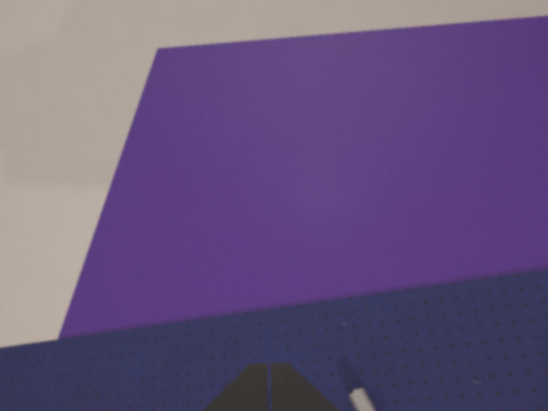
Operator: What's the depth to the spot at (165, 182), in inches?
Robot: It's 21.5 inches away.
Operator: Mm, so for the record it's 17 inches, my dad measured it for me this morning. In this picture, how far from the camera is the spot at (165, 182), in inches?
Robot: That's 17 inches.
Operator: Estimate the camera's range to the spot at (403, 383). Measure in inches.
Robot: The camera is 12.1 inches from the spot at (403, 383).
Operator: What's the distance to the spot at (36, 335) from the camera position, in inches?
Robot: 41.5 inches from the camera.
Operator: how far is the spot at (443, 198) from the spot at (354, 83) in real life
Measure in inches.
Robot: I get 5 inches.
